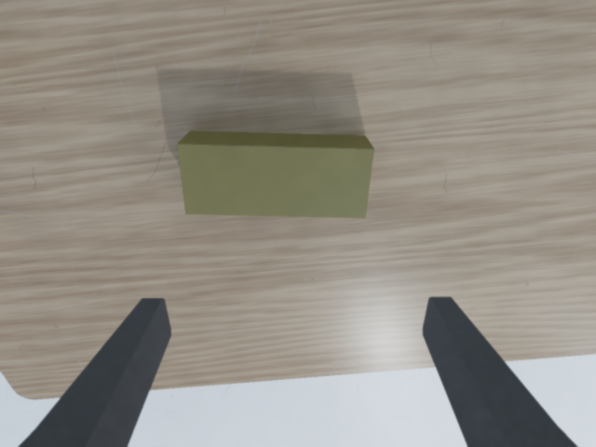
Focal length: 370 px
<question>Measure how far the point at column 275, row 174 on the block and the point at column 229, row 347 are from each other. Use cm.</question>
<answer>17.2</answer>
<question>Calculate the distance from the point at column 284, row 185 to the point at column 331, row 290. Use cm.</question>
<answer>10.7</answer>
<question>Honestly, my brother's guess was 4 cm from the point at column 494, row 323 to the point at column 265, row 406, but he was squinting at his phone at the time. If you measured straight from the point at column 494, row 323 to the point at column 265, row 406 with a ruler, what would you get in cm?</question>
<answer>21.5</answer>
